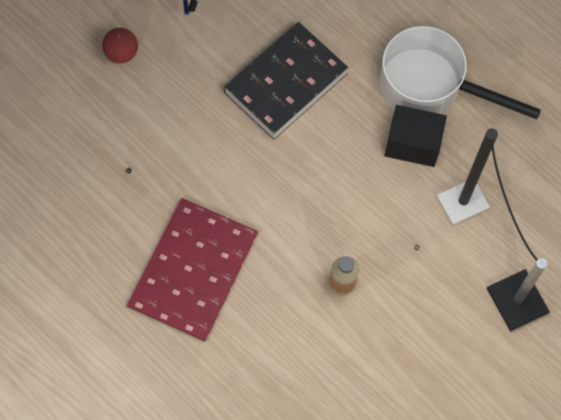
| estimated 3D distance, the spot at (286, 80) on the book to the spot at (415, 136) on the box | 0.3m |
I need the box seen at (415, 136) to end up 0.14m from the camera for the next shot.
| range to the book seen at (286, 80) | 2.88m |
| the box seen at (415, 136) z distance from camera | 2.79m |
